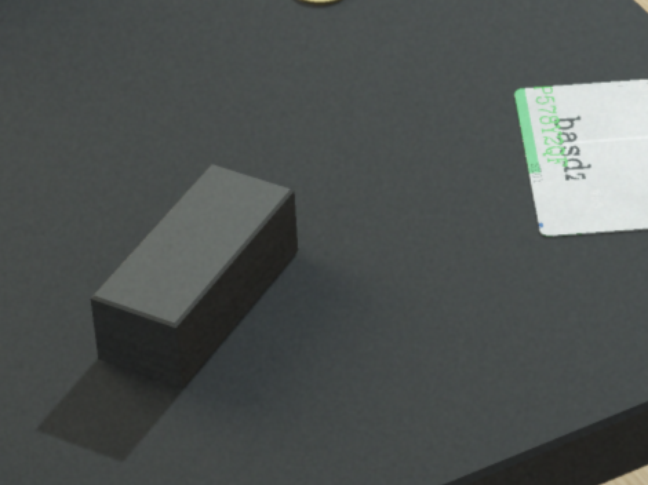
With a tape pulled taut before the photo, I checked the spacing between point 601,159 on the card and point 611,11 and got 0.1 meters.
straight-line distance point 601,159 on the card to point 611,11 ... 0.1 meters
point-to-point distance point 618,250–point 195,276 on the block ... 0.17 meters
